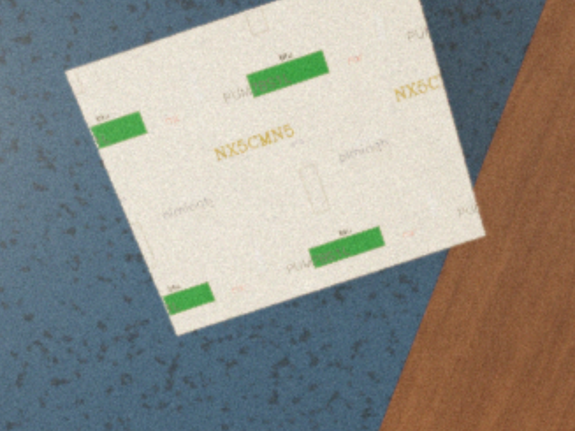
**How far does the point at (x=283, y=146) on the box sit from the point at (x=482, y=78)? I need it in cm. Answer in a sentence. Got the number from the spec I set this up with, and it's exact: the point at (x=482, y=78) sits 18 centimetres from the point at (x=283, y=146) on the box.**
It comes to 18 centimetres.

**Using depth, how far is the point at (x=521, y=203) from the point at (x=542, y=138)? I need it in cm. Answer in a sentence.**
I get 14 centimetres.

